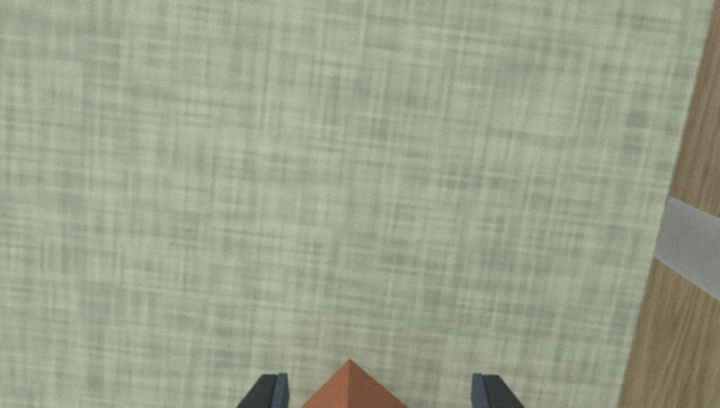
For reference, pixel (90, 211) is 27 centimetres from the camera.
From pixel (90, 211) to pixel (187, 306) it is 5.8 centimetres.
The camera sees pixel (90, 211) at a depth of 27 centimetres.
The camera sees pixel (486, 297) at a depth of 27.8 centimetres.
